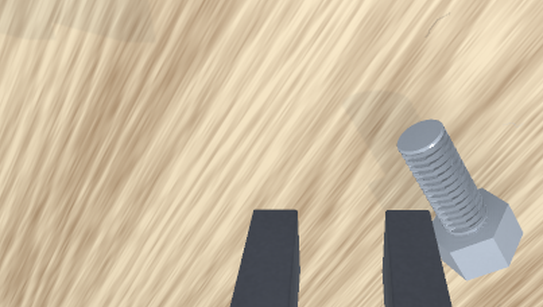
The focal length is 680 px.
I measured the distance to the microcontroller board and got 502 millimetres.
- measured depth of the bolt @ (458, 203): 153 millimetres
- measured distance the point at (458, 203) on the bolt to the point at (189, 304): 91 millimetres
